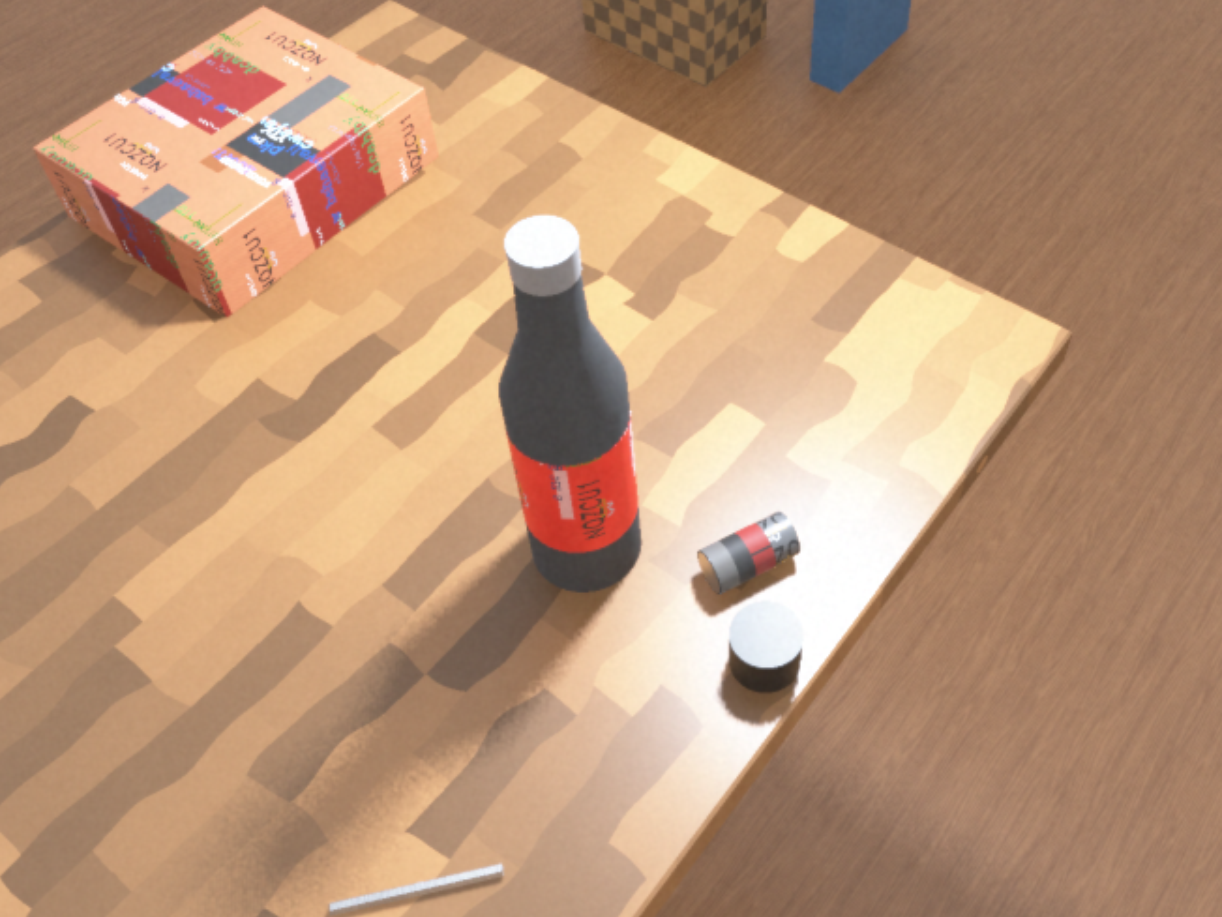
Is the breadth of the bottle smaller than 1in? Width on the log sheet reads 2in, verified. Nope
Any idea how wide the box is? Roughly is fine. 7in
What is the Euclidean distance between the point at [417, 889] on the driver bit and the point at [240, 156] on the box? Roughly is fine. 17in
